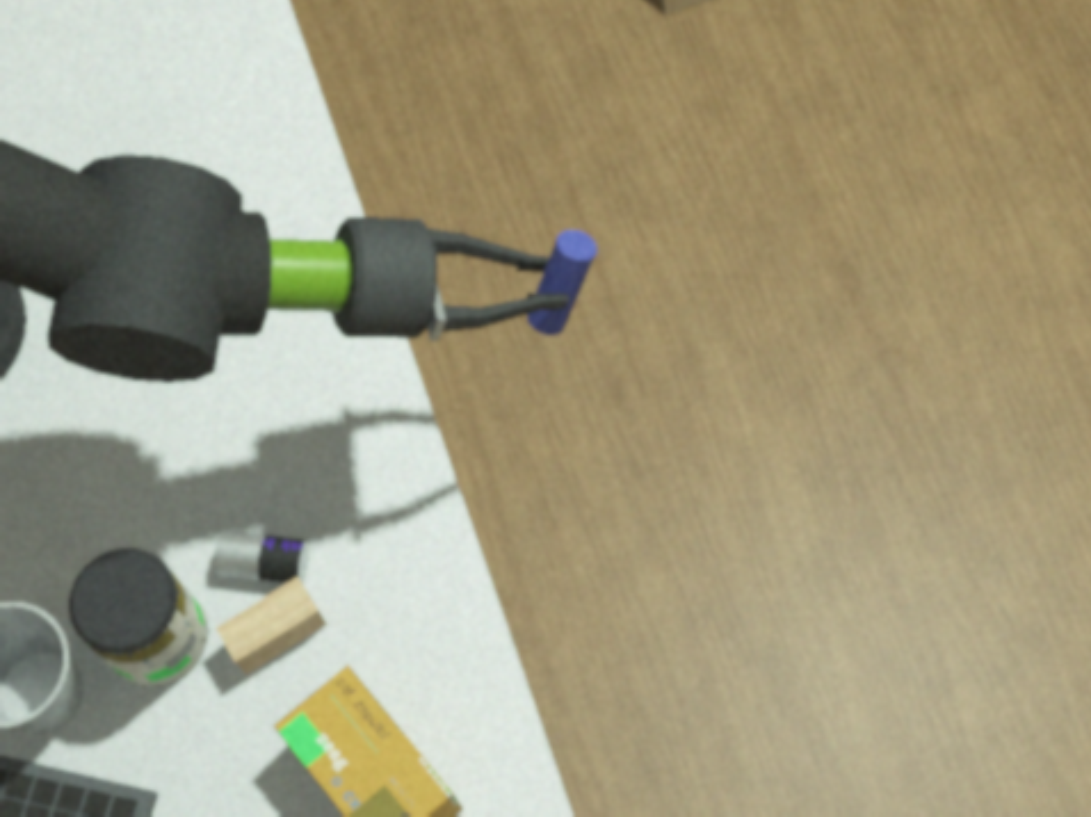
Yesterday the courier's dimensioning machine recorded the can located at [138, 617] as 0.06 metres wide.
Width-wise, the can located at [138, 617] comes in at 0.06 metres.
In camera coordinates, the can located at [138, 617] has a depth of 1.35 metres.
